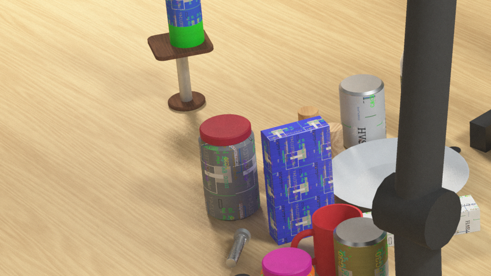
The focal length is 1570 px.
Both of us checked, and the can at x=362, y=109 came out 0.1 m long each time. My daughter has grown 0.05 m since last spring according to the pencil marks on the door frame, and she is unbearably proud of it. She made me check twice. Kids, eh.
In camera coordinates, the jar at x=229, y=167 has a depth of 2.1 m.
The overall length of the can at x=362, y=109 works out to 0.1 m.
